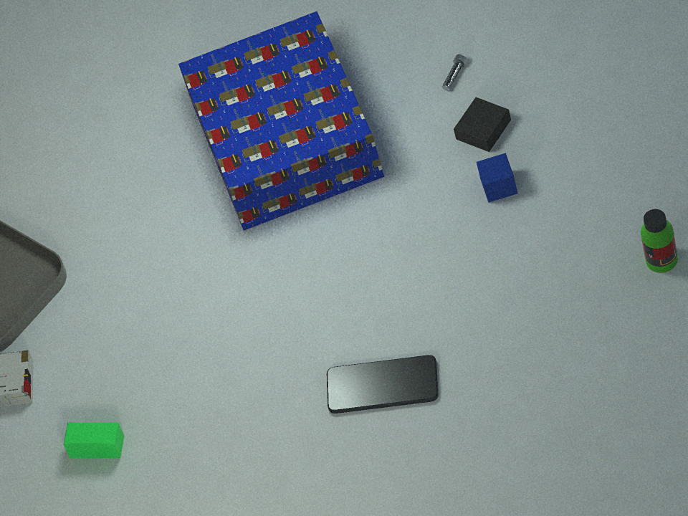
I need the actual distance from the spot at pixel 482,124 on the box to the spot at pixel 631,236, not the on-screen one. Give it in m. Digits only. 0.28
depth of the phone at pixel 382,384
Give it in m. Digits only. 4.39
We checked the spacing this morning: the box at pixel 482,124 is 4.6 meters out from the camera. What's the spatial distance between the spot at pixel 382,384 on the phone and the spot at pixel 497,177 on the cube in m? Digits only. 0.35
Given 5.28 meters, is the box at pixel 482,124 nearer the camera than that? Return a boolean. true
